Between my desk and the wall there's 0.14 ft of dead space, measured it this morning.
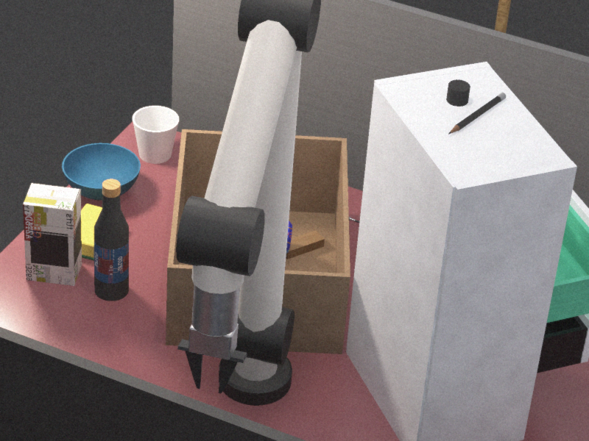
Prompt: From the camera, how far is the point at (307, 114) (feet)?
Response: Roughly 11.6 ft.

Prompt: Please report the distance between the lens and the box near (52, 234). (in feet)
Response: Roughly 9.9 ft.

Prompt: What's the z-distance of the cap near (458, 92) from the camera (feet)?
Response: Roughly 8.5 ft.

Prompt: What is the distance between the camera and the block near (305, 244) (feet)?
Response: Roughly 10.4 ft.

